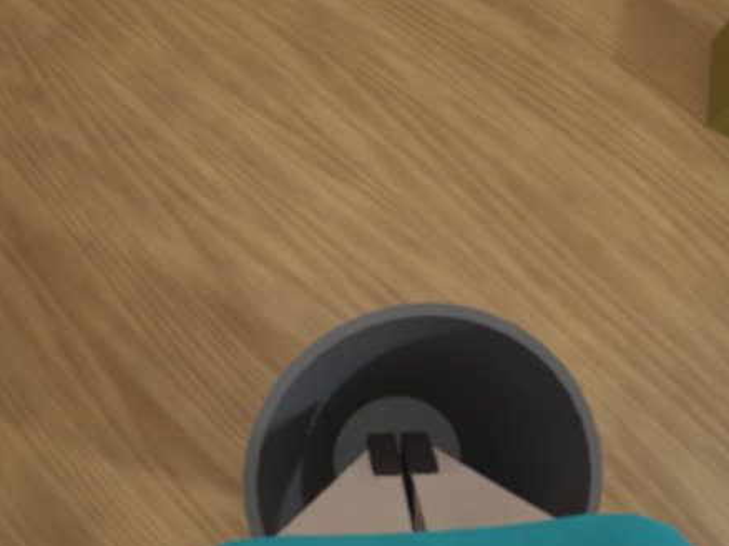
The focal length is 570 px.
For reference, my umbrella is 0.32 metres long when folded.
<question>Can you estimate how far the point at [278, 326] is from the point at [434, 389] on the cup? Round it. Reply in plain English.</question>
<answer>The segment joining the point at [434, 389] on the cup and the point at [278, 326] has a length of 0.08 metres.</answer>
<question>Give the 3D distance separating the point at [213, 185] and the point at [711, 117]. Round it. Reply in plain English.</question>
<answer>The segment joining the point at [213, 185] and the point at [711, 117] has a length of 0.27 metres.</answer>
